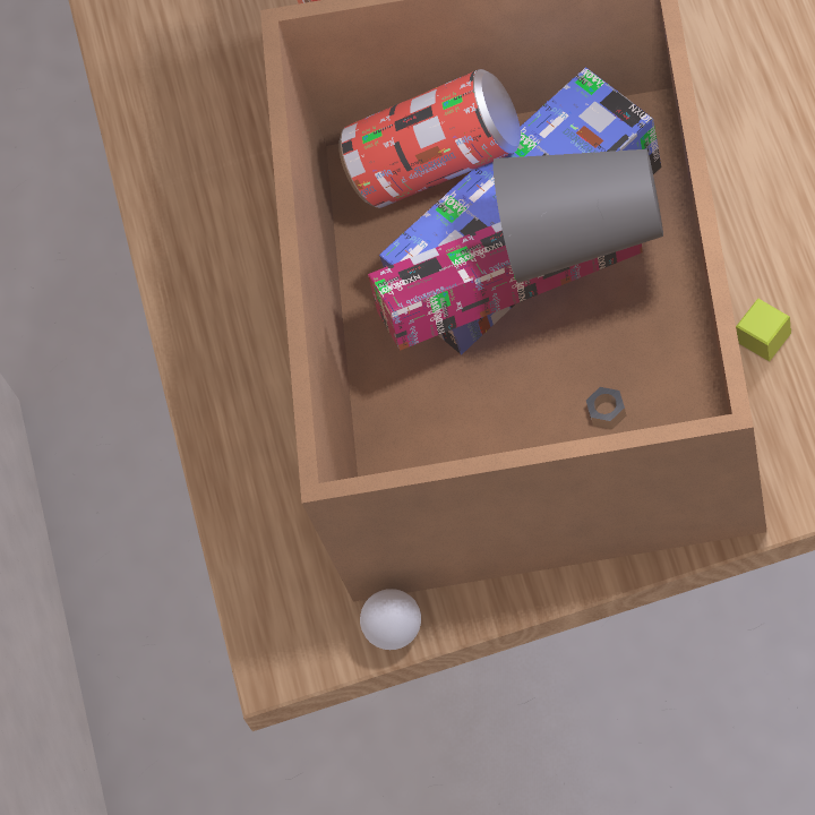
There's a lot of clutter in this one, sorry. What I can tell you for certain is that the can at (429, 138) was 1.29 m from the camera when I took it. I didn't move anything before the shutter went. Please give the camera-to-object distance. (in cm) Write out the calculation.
Distance from the camera = 129.0 cm (given)
There's nothing to calculate: the depth is 129.0 cm.
